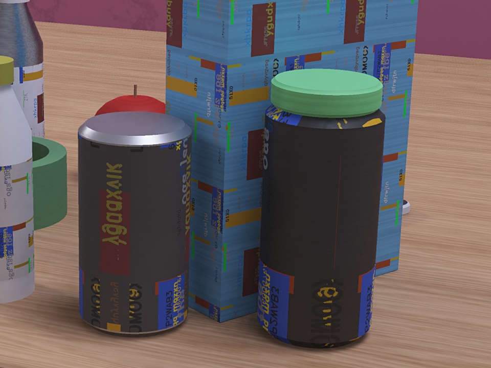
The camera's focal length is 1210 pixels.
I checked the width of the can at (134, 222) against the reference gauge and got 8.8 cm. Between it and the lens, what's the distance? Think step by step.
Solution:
True span ~ 8.8 cm, as given
Opposite edges: (79, 224), (190, 224)
Span in pixels = 190 - 79 = 111 px
Depth = focal length * true span / span in pixels = 1210 * 8.8 / 111 = 95.9 cm
